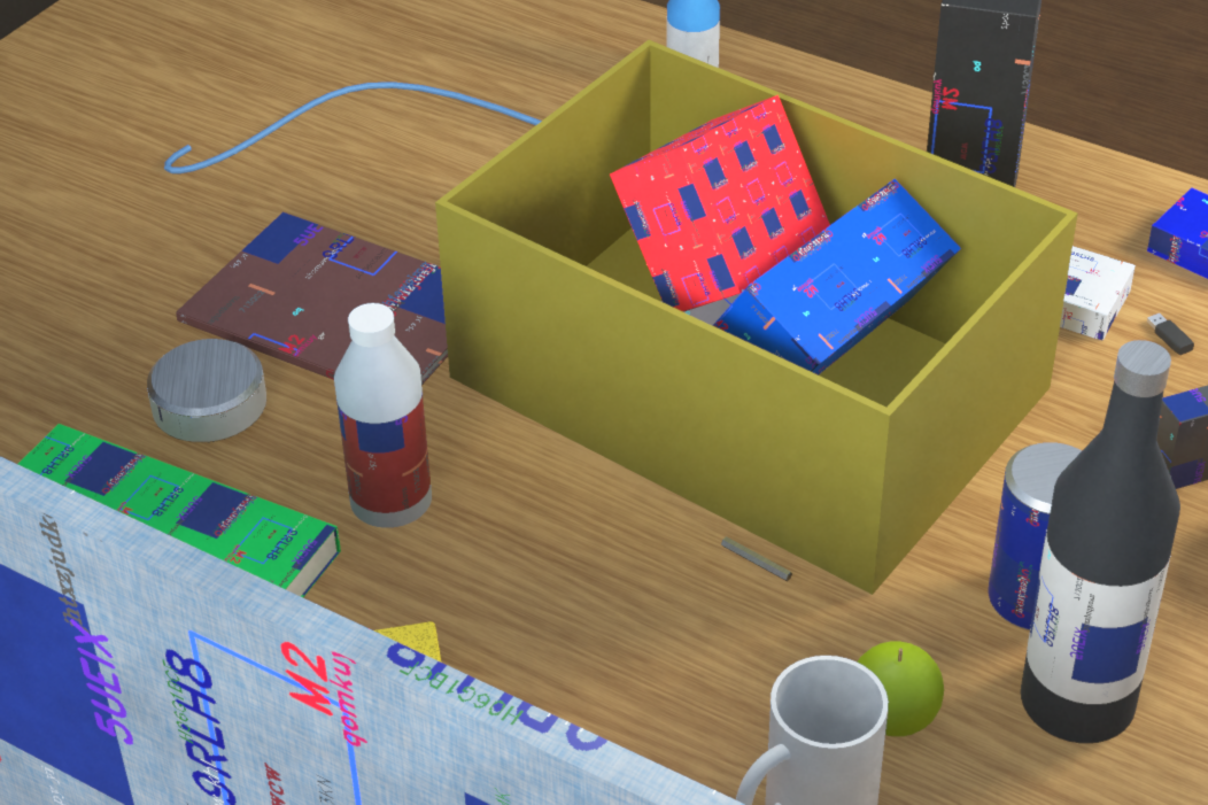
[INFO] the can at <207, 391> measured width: 0.08 meters
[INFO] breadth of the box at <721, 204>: 0.11 meters
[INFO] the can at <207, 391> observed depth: 1.6 meters
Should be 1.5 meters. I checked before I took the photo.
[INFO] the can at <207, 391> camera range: 1.5 meters
